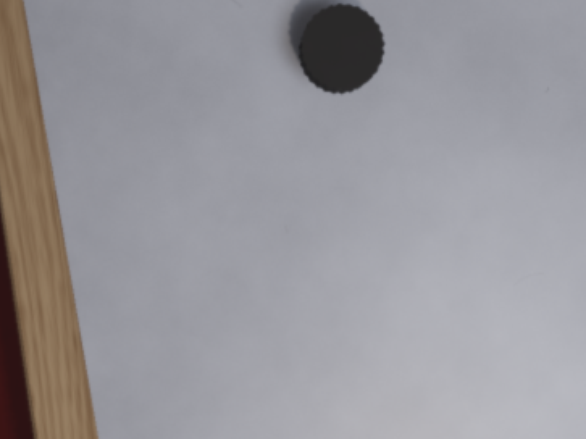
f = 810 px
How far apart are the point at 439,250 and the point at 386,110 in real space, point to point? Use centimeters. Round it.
7 centimeters
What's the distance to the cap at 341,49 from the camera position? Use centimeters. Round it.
35 centimeters
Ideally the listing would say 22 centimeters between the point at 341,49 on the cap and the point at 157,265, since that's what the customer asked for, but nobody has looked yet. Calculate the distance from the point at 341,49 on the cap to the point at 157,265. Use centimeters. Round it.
13 centimeters
